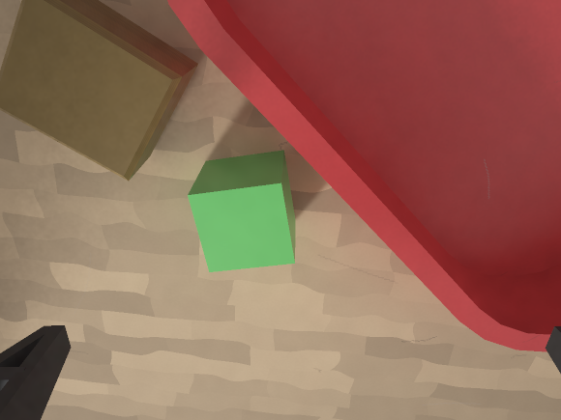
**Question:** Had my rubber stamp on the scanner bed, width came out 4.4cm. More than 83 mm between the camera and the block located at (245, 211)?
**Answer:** Yep.

